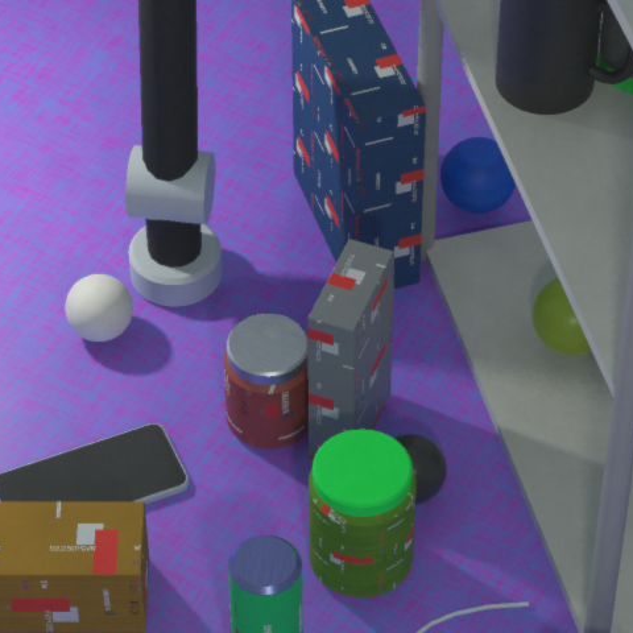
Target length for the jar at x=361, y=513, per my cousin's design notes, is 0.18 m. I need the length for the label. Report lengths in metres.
I'd say 0.13 meters.
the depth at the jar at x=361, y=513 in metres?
It's 1.95 meters away.
